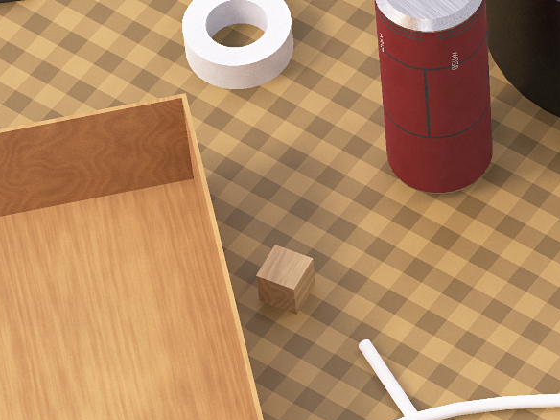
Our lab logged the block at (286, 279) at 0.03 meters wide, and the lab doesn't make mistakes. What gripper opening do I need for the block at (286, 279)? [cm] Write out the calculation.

Actual span = 3.0 cm (given)
There's nothing to calculate: the width is 3.0 cm.
